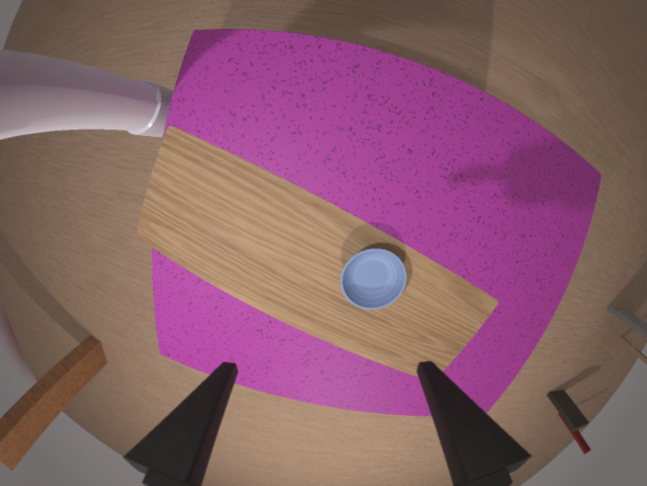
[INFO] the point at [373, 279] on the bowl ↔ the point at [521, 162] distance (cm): 30.4
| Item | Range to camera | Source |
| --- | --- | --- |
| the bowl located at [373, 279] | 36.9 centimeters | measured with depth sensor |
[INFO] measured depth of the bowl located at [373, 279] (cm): 36.9
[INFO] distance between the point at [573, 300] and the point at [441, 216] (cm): 169.8
